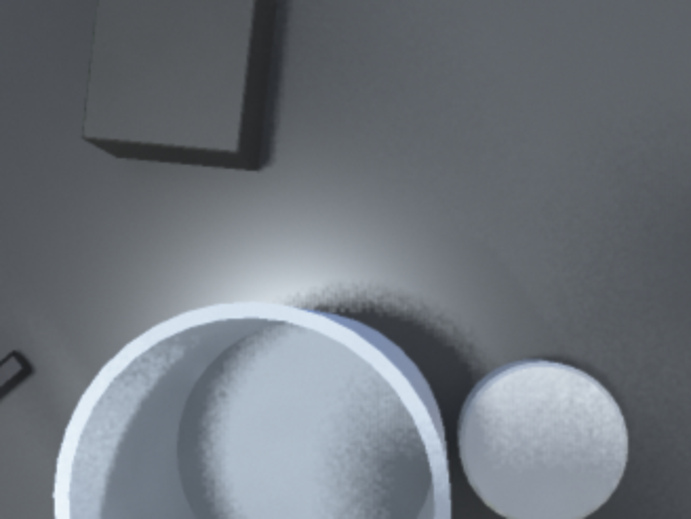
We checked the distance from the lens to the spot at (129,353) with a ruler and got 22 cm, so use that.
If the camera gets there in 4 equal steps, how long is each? 5.5 cm.
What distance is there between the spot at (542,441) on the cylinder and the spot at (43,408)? 13.2 cm.
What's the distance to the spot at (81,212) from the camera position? 32.3 cm.
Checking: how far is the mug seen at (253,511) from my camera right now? 31.2 cm.
